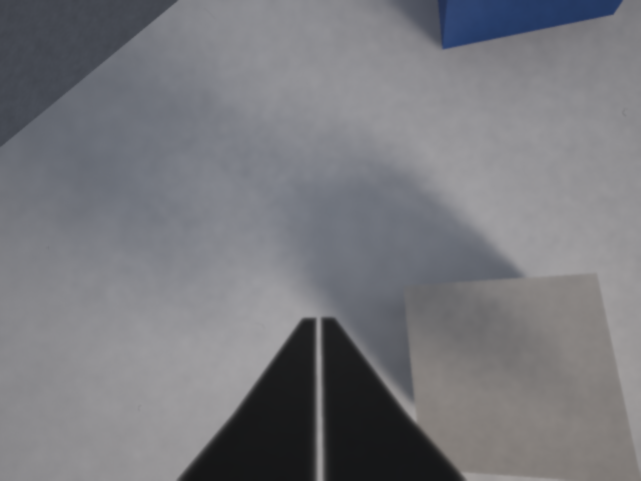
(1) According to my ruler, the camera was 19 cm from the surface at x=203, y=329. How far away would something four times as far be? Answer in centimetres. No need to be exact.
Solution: 76
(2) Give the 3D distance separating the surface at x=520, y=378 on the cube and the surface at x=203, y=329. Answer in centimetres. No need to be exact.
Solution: 16
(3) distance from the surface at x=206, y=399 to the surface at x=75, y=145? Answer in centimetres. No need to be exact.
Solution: 21
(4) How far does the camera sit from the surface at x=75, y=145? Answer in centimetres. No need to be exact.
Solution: 25
